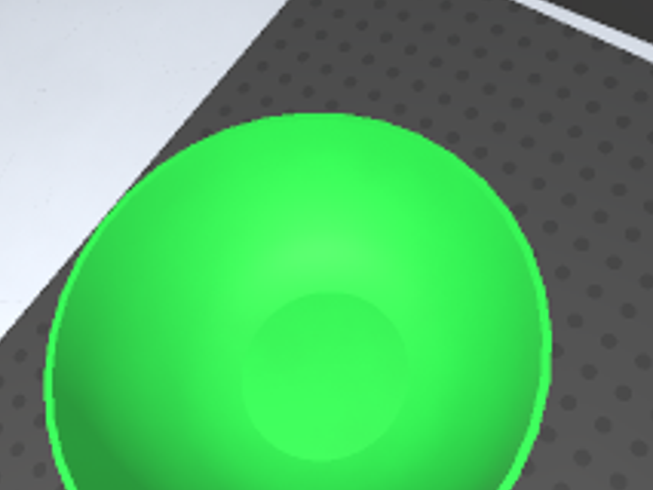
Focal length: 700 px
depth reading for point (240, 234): 31.4cm.
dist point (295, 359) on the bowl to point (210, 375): 3.8cm.
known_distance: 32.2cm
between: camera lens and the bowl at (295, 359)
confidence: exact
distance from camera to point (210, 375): 32.5cm.
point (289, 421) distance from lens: 31.2cm.
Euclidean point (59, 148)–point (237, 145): 15.1cm.
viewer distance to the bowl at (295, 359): 32.2cm.
